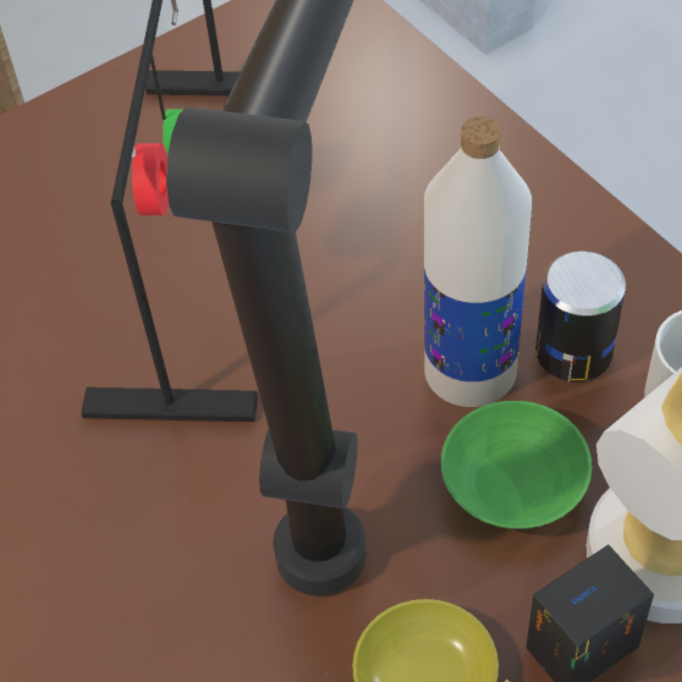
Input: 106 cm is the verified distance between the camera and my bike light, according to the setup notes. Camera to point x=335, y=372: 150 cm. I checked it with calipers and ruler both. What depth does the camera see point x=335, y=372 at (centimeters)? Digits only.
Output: 150
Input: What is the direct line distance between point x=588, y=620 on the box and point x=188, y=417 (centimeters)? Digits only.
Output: 48.7
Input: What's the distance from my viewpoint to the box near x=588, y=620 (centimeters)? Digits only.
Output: 119
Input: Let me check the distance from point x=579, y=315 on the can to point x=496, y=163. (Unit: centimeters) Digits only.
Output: 22.1
